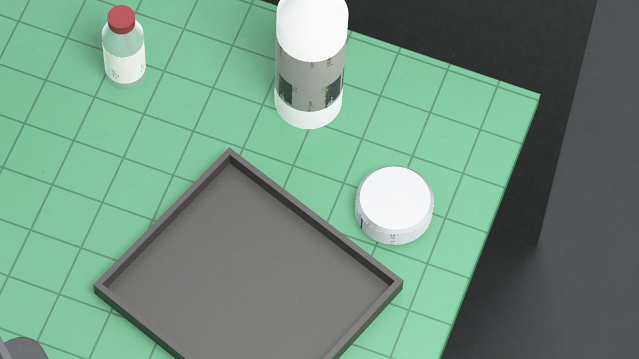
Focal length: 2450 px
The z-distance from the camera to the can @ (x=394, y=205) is 2.66 m.
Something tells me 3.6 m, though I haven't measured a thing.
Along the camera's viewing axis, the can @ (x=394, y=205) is 2.66 m out.
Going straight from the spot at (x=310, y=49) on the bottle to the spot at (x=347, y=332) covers 0.31 m.
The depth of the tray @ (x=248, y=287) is 2.65 m.
